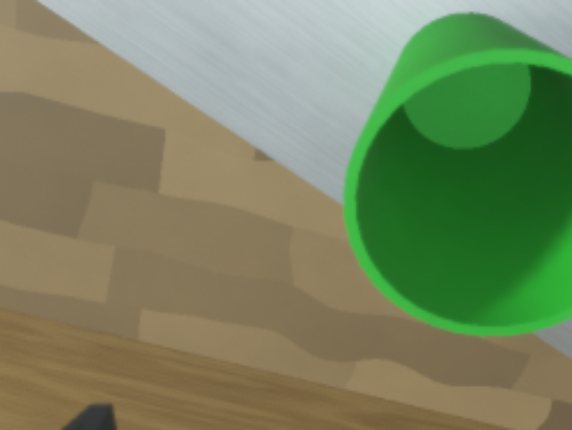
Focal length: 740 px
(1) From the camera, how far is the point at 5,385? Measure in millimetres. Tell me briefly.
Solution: I'd estimate 619 mm.
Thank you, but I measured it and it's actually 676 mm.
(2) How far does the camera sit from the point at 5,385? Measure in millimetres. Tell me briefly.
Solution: According to the information above, 676 mm.
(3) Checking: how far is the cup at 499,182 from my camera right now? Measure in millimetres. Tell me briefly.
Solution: 268 mm.
